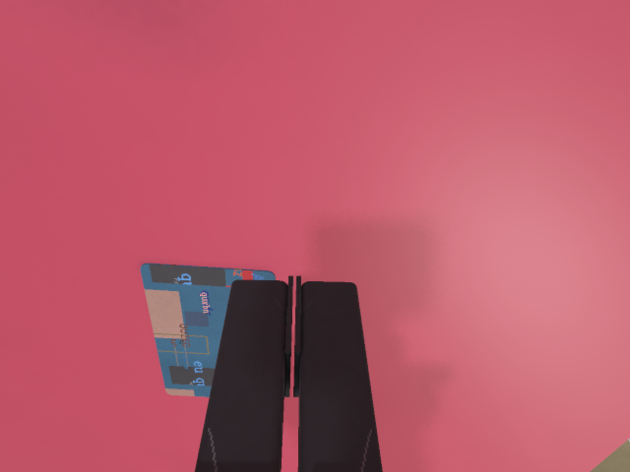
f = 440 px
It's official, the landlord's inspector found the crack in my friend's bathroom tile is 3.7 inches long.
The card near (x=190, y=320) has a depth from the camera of 7.6 inches.
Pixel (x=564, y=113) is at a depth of 5.4 inches.
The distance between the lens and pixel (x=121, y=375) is 8.6 inches.
